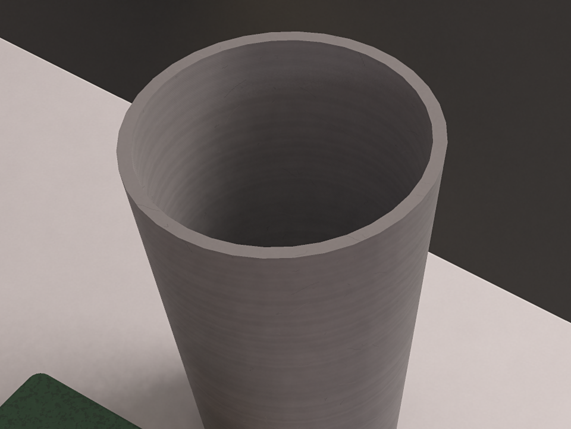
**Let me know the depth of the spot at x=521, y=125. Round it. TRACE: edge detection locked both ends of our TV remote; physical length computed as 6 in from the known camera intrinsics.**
54 in

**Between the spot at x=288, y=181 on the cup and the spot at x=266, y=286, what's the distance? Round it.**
3 in

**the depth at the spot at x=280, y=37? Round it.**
14 in

